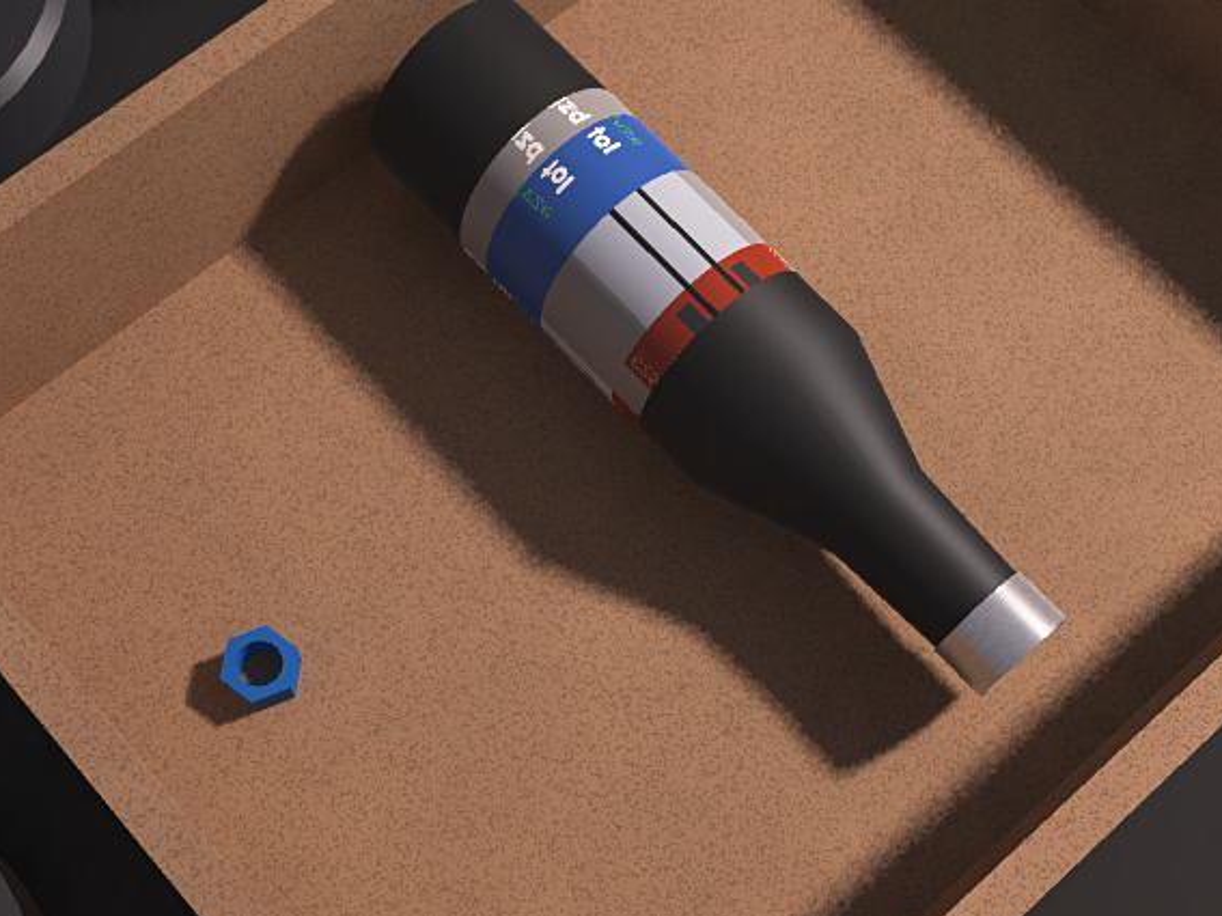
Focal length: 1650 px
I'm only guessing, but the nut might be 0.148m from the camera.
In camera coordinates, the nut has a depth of 0.452m.
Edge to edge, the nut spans 0.021m.
